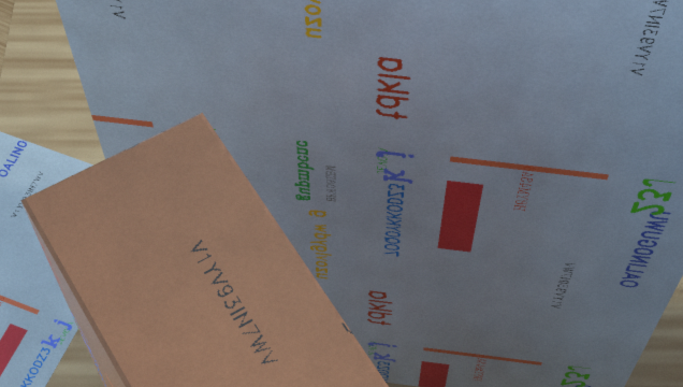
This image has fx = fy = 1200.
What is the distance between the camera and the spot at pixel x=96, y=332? The spot at pixel x=96, y=332 sits about 19.9 cm away.
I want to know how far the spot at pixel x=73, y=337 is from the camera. Somewhere near 41.4 cm.
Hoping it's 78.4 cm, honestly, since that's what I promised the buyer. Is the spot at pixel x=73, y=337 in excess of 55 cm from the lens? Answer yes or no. no
